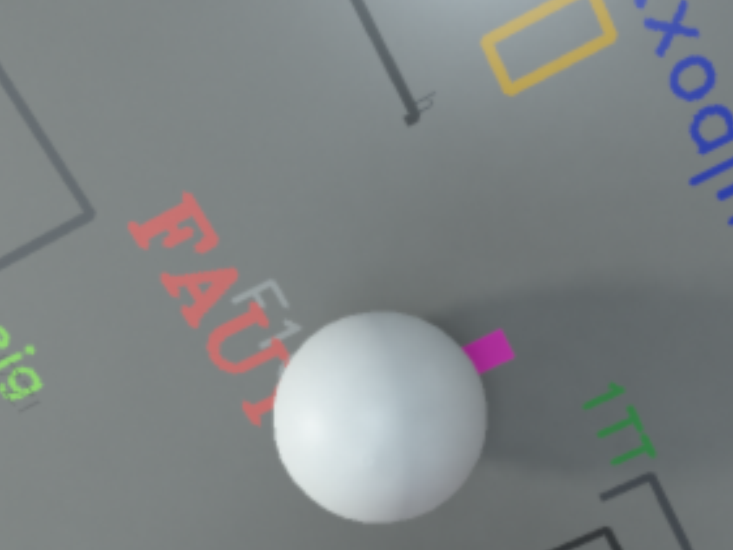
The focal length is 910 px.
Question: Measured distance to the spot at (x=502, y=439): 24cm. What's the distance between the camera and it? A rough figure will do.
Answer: 24cm

